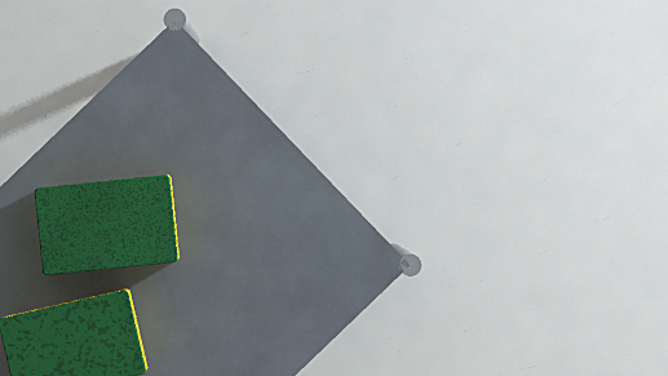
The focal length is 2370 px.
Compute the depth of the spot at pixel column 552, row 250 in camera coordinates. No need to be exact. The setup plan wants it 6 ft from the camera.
7 ft
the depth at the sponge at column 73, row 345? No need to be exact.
6 ft
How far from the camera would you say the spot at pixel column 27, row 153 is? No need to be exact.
7 ft
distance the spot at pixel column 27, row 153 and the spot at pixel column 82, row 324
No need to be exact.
1 ft
